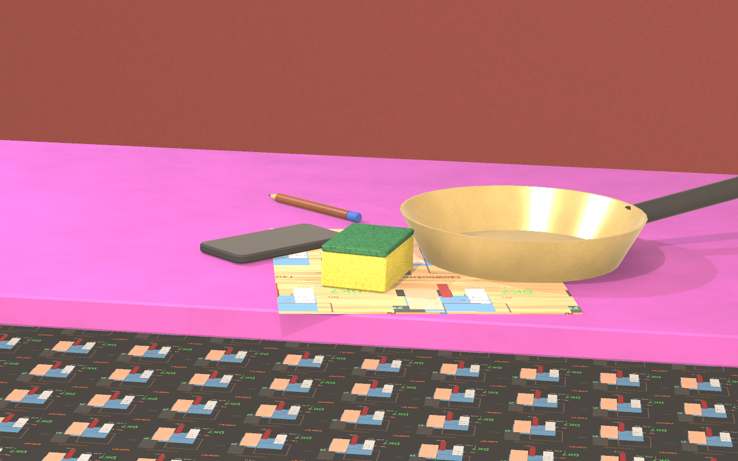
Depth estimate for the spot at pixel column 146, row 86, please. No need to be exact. approximately 5 metres
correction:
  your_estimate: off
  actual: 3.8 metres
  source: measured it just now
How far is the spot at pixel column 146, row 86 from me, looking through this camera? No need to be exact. 3.8 metres
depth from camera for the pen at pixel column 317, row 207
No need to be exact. approximately 1.5 metres
